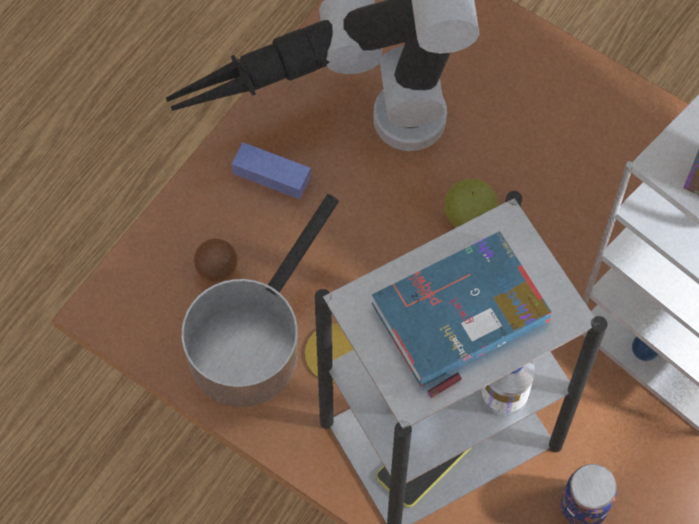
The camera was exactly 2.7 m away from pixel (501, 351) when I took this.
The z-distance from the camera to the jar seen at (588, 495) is 3.1 m.
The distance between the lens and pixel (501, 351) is 2.7 m.
